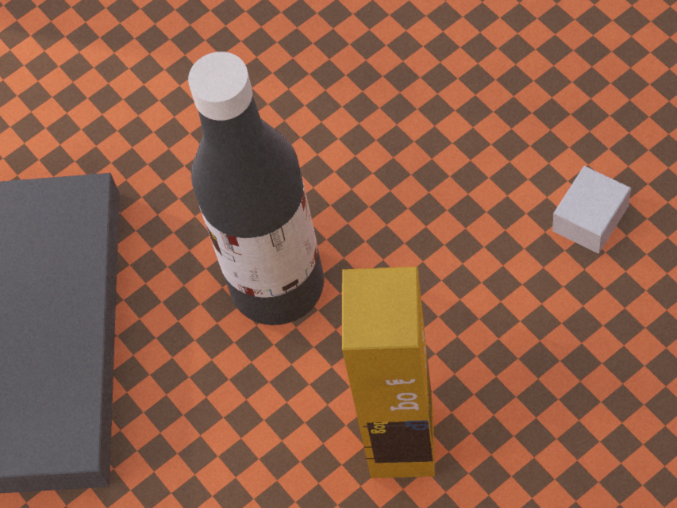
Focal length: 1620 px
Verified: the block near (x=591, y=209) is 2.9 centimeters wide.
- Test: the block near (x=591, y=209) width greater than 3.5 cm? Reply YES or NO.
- NO
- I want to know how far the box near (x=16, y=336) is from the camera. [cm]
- 80.6 cm
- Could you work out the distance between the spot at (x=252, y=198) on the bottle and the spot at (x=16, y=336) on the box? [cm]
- 16.6 cm
